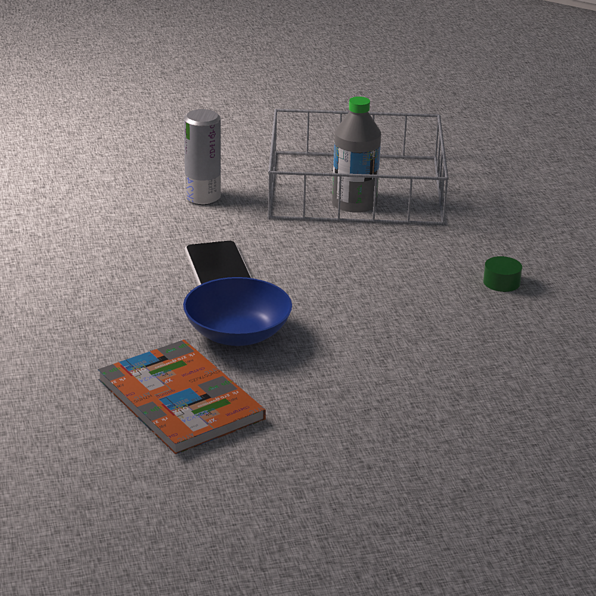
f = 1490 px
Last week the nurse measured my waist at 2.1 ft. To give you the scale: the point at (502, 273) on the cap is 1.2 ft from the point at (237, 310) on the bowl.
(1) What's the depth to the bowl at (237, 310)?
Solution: 6.4 ft
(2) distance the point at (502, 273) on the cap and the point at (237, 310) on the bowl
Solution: 1.2 ft
